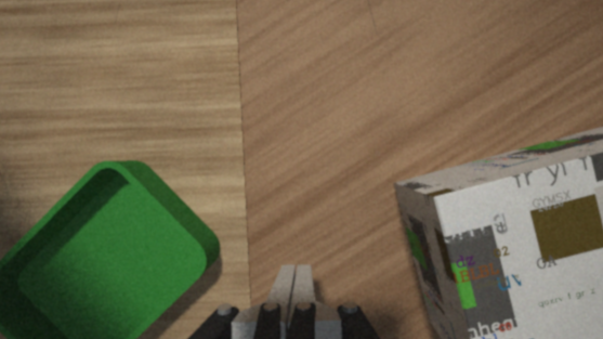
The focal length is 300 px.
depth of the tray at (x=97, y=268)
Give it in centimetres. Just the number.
20.3

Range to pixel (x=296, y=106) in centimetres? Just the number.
19.4

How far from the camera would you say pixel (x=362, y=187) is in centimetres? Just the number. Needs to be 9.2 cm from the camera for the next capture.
19.4

